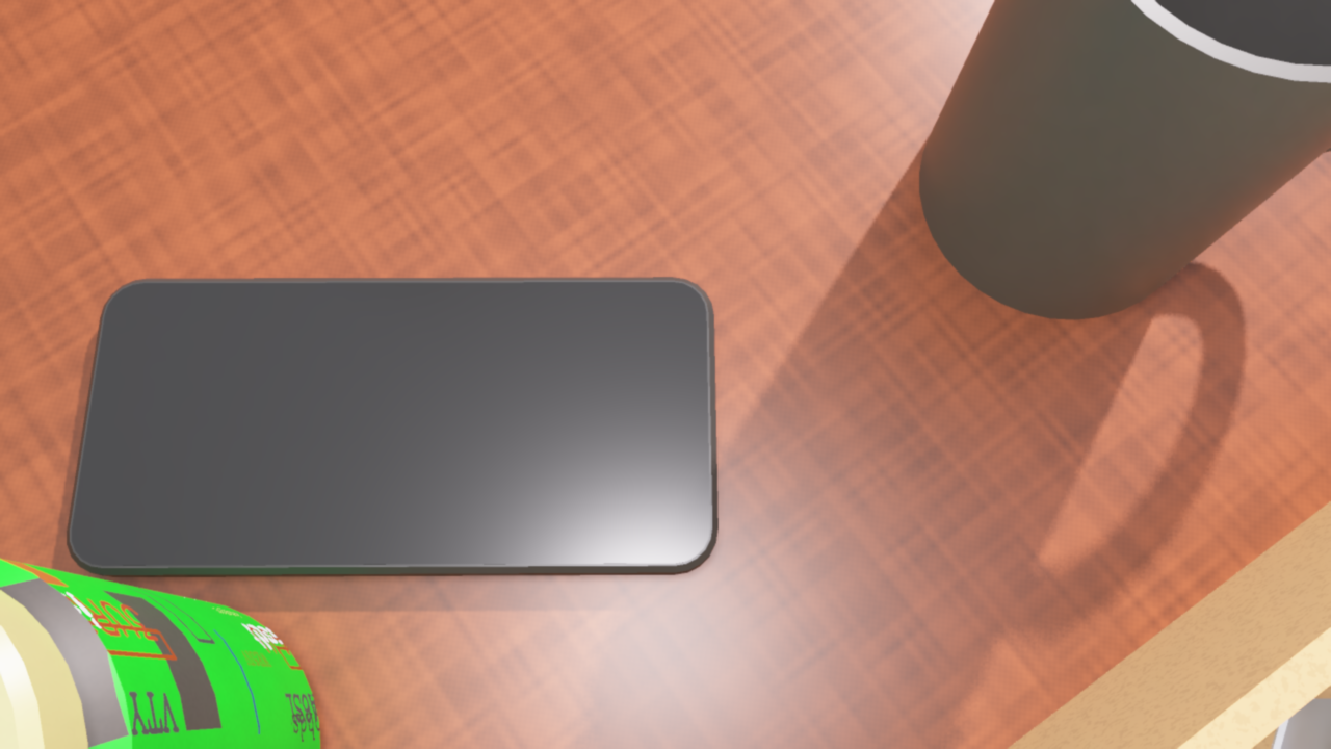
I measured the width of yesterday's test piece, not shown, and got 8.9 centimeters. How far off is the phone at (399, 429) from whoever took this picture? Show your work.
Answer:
Real size ≈ 7.4 cm
Endpoints: (391, 278), (392, 576)
Size in pixels = √((392 − 391)² + (576 − 278)²) = 298 px
Focal length ≈ 1070 px
Depth = focal length × real size ÷ size in pixels = 1070 × 7.4 ÷ 298 = 26.6 cm
